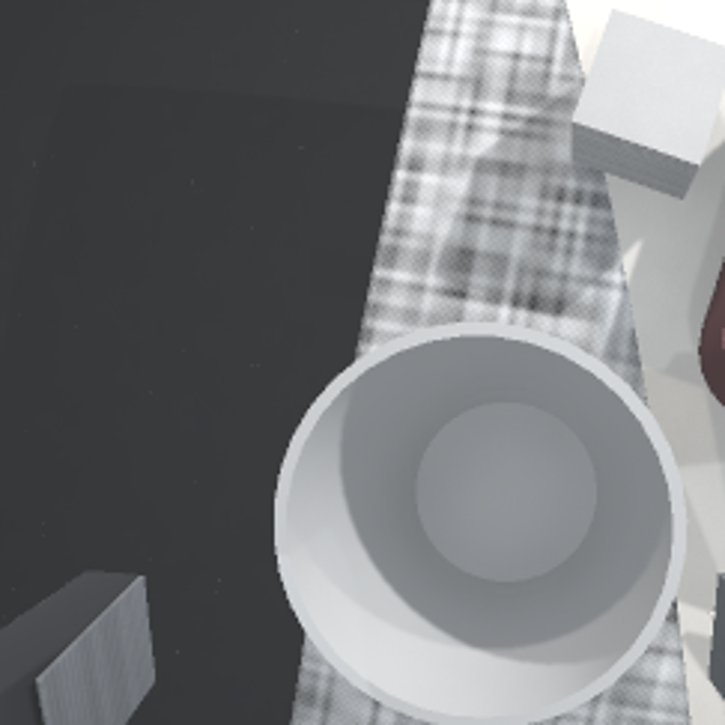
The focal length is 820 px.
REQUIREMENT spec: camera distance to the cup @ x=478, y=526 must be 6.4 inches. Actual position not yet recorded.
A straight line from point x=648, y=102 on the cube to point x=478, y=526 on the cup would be 5.5 inches long.
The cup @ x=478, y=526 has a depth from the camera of 9.9 inches.
